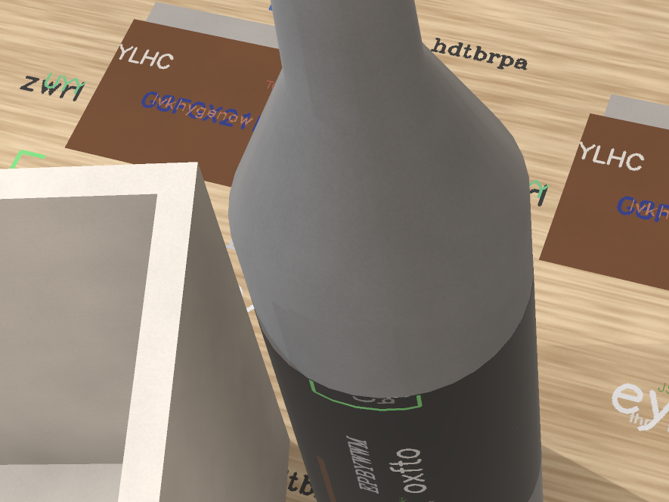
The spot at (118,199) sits 441mm from the camera.
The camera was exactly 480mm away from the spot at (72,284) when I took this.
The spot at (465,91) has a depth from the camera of 386mm.
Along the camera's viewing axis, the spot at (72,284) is 480mm out.
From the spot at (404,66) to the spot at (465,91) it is 38mm.
